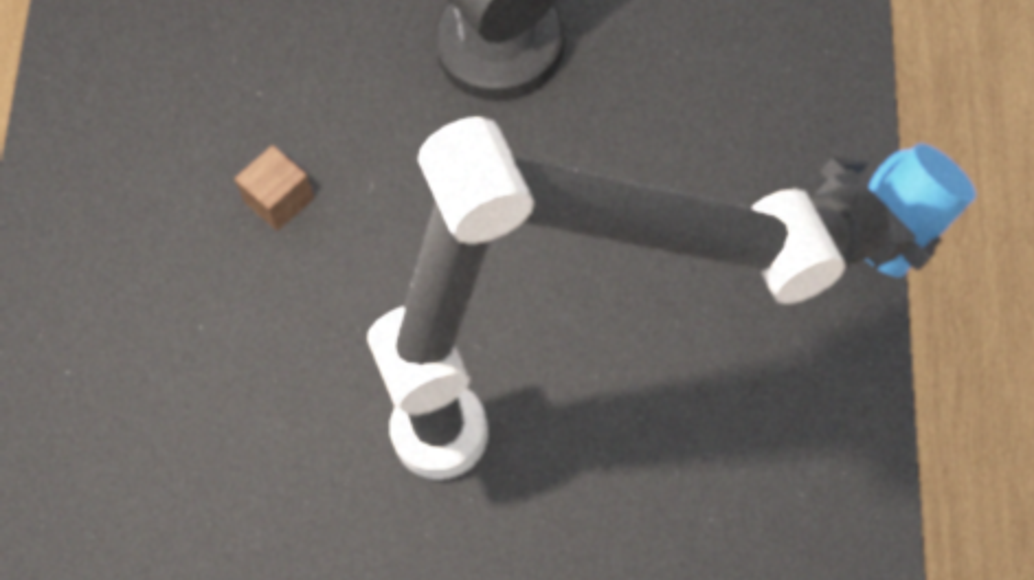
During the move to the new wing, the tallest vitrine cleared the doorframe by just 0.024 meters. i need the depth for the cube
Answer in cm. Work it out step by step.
Actual span ≈ 6.7 cm
Endpoints: (252, 165), (298, 212)
Apparent span = √((298 - 252)² + (212 - 165)²) = 66 px
Focal length ≈ 2190 px
Distance from the camera = focal length × actual span / apparent span = 2190 × 6.7 / 66 = 222.3 cm
